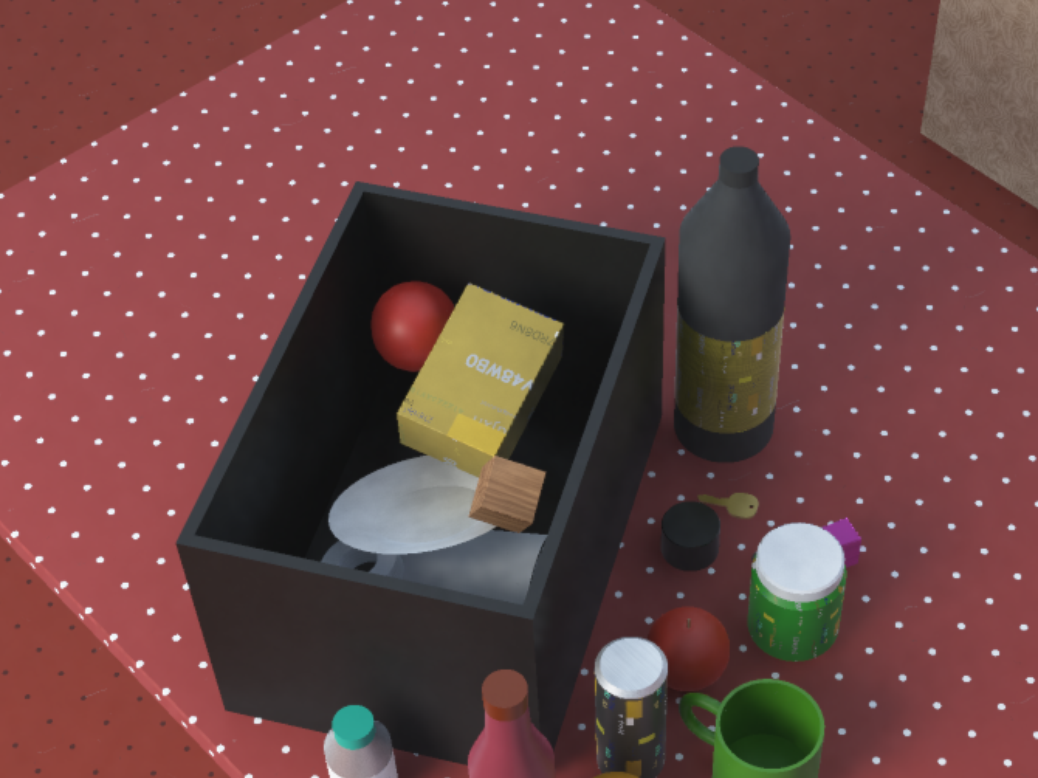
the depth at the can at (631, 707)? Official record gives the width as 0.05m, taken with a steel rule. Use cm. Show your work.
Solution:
Physical size = 5.0 cm (given)
Edges: (595, 709), (665, 709)
Size in pixels = 665 − 595 = 70 px
Focal length ≈ 1990 px
Depth = focal length × physical size / size in pixels = 1990 × 5.0 / 70 = 142.1 cm
